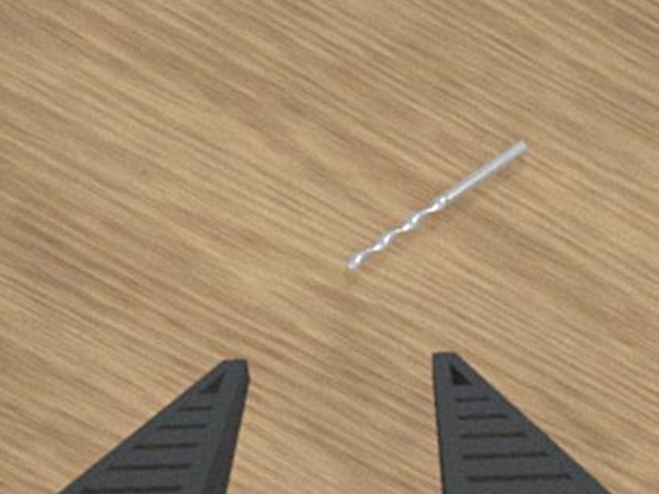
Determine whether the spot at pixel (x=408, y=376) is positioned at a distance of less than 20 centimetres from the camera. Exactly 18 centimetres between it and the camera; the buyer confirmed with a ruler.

Yes.

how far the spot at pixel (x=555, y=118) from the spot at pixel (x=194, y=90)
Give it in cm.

10

